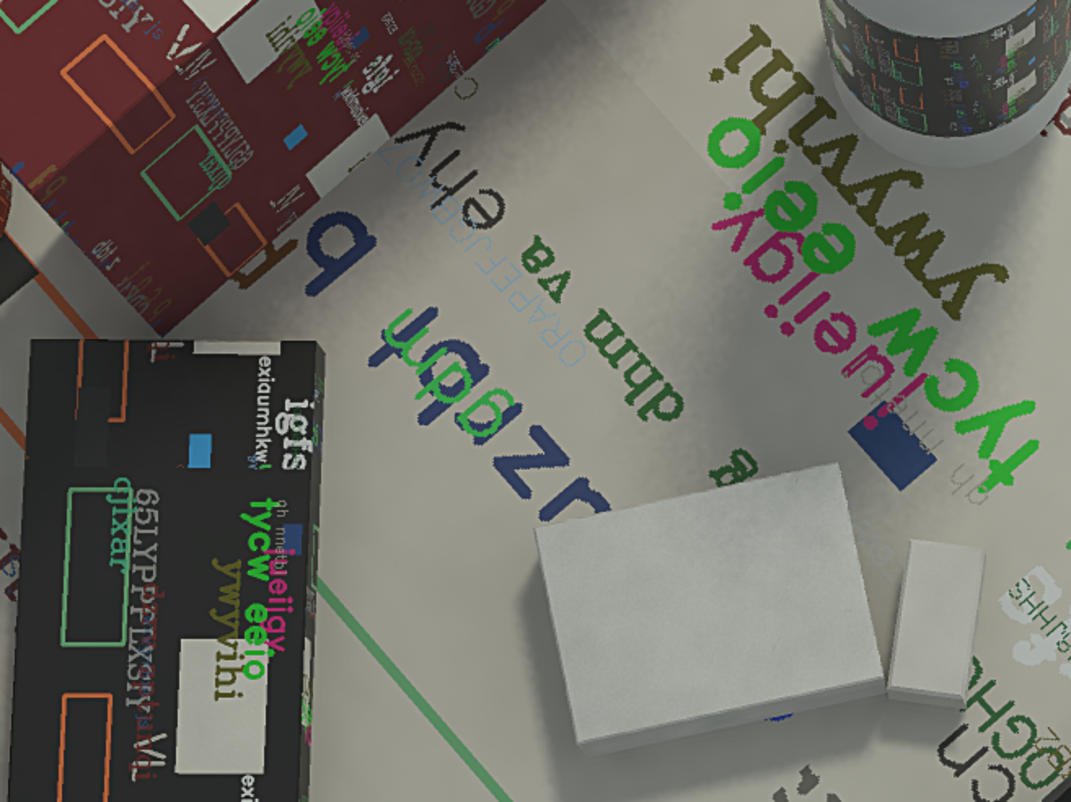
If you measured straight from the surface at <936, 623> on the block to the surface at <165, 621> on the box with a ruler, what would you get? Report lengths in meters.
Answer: 0.27 m
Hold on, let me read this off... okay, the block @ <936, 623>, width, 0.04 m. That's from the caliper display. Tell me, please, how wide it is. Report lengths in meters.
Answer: 0.04 m
